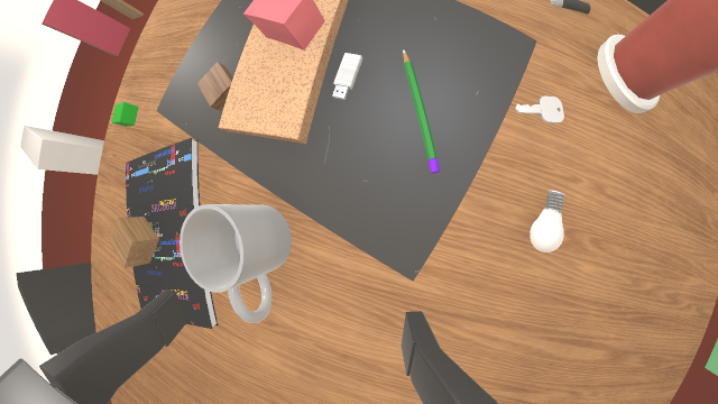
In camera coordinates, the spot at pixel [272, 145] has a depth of 0.265 meters.
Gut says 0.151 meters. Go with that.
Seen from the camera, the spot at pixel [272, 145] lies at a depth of 0.265 meters.
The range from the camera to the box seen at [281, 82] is 0.242 meters.
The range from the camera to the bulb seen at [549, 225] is 0.187 meters.
